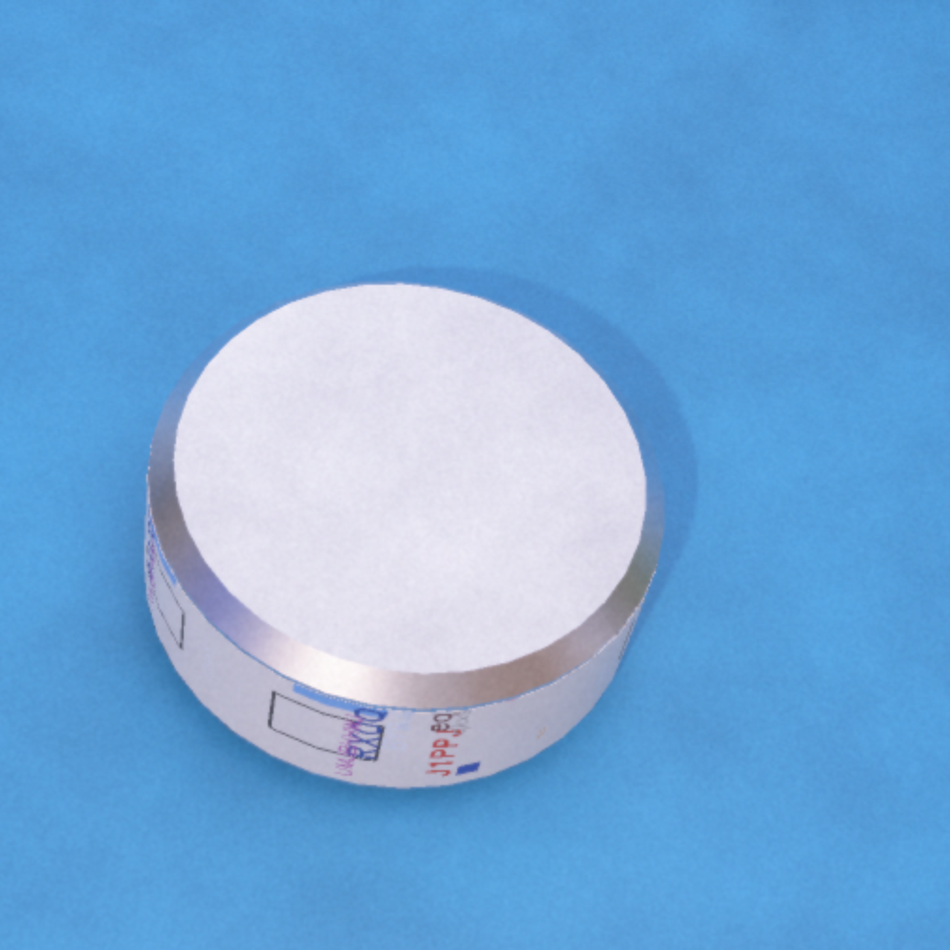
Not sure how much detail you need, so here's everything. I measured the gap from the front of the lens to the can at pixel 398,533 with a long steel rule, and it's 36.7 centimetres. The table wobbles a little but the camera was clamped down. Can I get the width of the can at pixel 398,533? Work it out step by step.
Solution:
Distance = 36.7 cm, as given
Opposite edges: (152, 441), (633, 625)
Span in pixels = sqrt((633 - 152)^2 + (625 - 441)^2) = 515 px
Focal length ≈ 2290 px
True span = distance * span in pixels / focal length = 36.7 * 515 / 2290 = 8.3 cm
